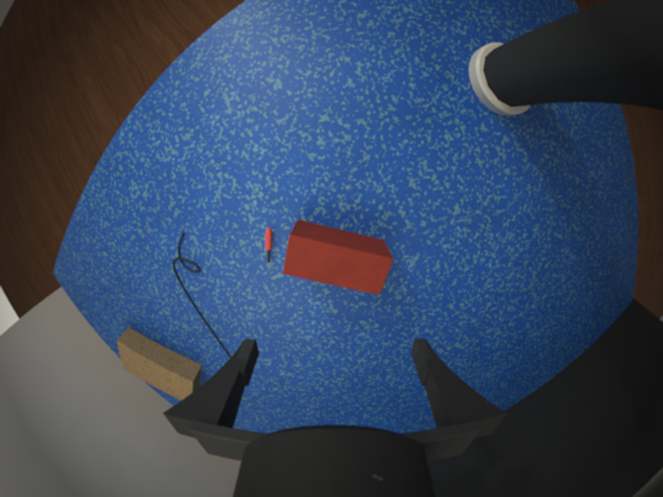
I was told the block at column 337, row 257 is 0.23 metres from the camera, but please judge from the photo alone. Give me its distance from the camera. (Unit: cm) approximately 24.3 cm
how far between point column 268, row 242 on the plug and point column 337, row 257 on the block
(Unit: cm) approximately 9.1 cm
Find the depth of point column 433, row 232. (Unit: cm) approximately 29 cm
